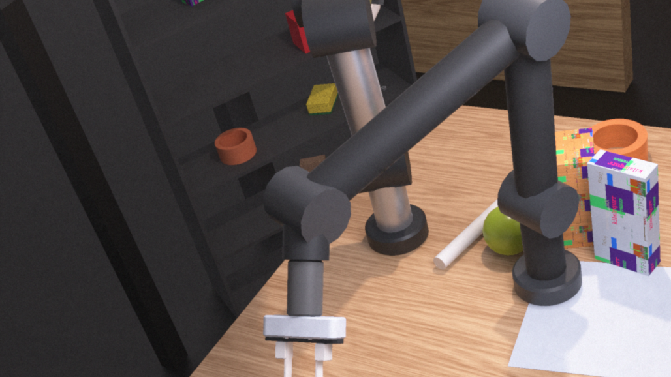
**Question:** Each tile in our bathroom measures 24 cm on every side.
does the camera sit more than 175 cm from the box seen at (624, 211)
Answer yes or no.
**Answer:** no

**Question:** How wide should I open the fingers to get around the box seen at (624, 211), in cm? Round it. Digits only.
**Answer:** 10

